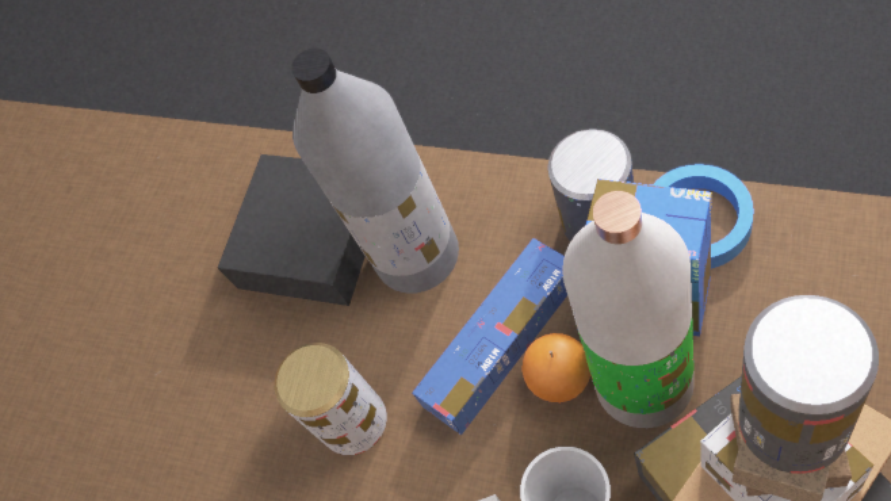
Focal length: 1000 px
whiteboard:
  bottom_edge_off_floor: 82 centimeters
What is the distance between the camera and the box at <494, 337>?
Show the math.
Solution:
Physical size ≈ 5.6 cm
Edges: (473, 316), (521, 353)
Apparent size = √((521 - 473)² + (353 - 316)²) = 61 px
Depth = focal length × physical size / apparent size = 1000 × 5.6 / 61 = 91.8 cm
